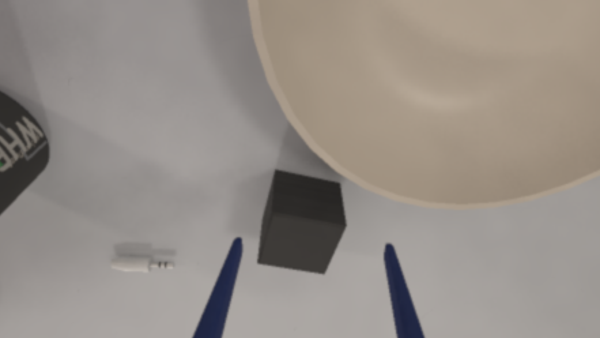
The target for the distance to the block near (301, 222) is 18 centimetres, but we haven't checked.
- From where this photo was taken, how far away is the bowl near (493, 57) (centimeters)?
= 15
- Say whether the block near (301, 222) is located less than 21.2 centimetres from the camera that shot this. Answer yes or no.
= Yes.
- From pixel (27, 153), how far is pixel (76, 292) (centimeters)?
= 12.5
